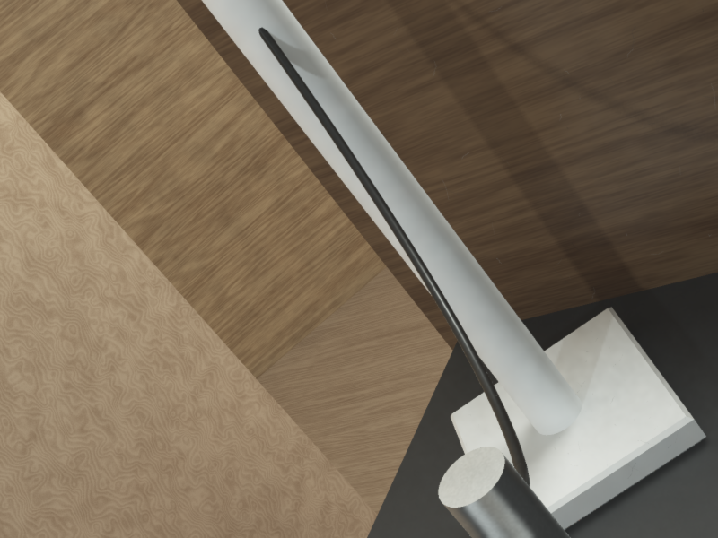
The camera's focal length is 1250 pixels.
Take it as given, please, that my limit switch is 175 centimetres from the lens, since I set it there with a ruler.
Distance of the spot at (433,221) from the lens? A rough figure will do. 52 centimetres
